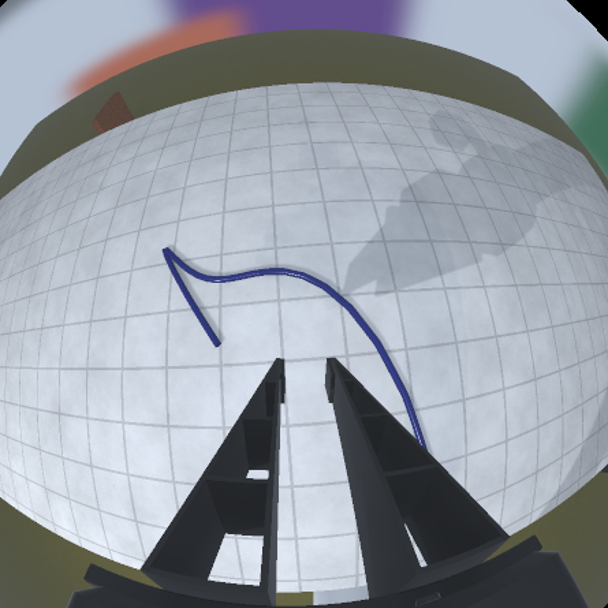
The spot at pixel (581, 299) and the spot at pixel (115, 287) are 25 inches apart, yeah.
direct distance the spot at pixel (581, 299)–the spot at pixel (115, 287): 25 inches
